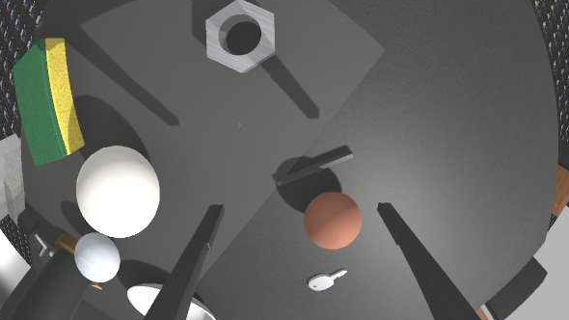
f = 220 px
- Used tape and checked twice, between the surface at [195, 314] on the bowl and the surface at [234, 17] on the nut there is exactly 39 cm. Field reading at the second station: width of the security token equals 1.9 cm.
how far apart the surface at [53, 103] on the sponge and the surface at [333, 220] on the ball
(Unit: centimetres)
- around 27 cm
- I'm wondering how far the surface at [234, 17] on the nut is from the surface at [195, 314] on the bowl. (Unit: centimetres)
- 39 cm
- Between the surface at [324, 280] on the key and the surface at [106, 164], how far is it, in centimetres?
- around 25.8 cm
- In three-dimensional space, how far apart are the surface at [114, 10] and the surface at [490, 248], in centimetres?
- around 62.5 cm
